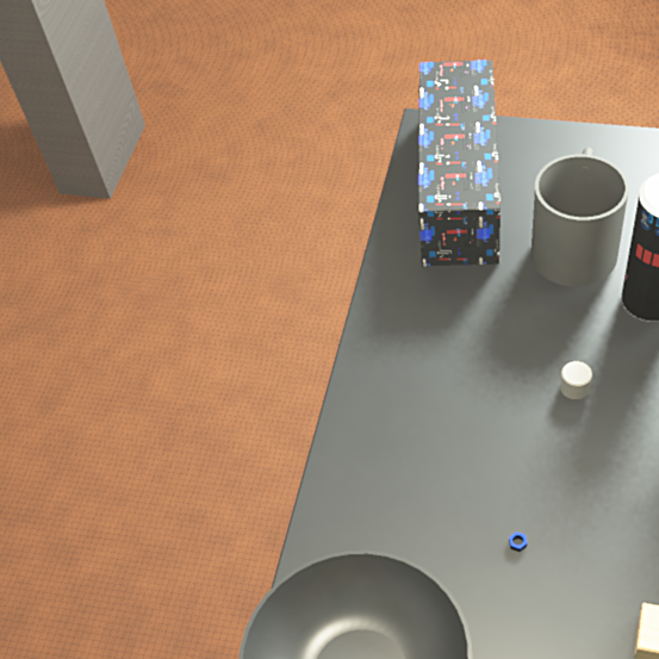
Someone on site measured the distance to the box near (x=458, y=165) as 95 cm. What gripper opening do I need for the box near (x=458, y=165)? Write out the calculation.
Distance from the camera ≈ 95.0 cm (from the question)
Edge pixels: (418, 162), (497, 162)
Apparent span = 497 - 418 = 79 px
Focal length ≈ 1040 px
Actual span = distance from the camera * apparent span / focal length = 95.0 * 79 / 1040 = 7.2 cm
